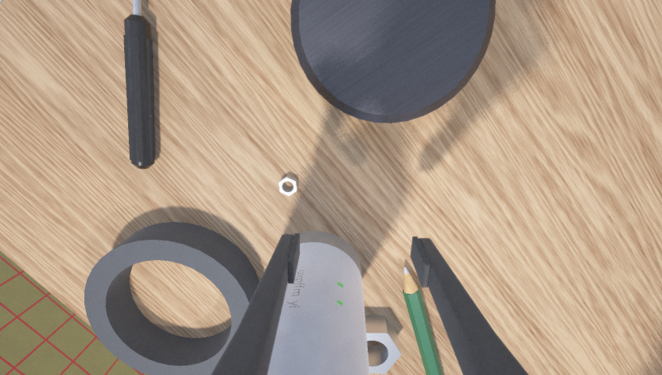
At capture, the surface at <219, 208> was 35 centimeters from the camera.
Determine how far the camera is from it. The camera is 35 centimeters from the surface at <219, 208>.
